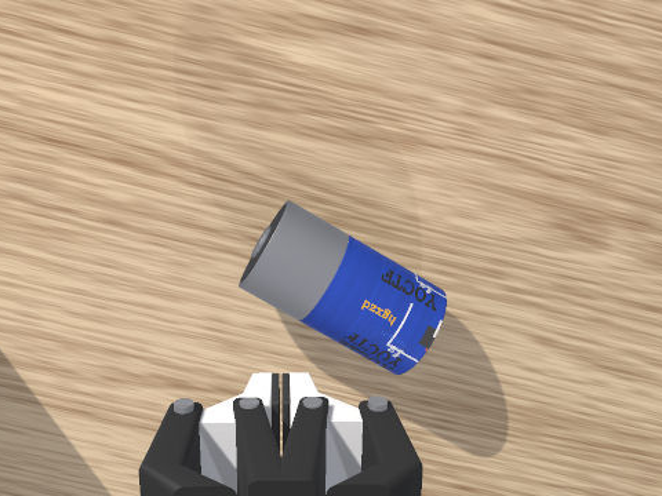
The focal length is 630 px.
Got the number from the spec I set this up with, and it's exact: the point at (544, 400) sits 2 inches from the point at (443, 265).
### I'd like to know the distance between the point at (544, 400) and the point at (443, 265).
2 inches

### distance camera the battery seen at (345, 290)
5.8 inches

